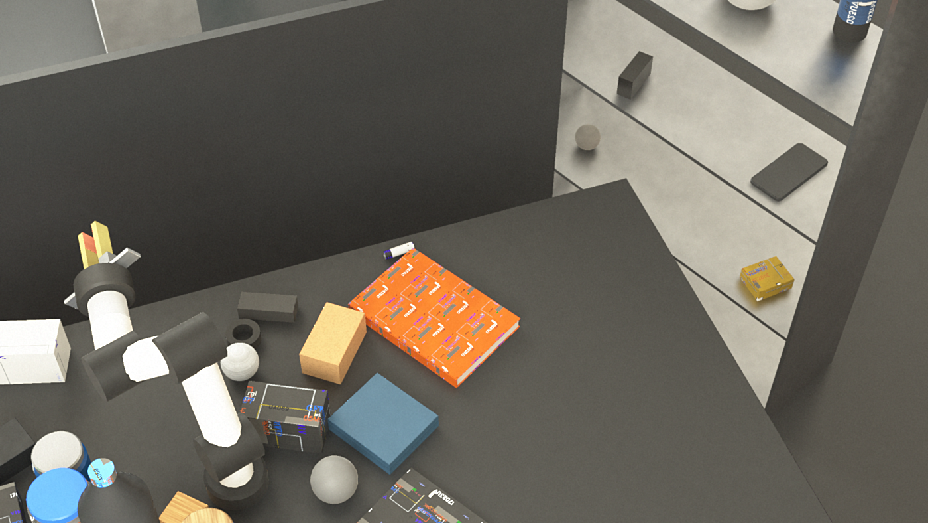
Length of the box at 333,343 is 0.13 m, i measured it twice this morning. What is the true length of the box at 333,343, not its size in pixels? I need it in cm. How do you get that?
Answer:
Physical span = 13.0 cm (your figure)
So the length is 13.0 cm.
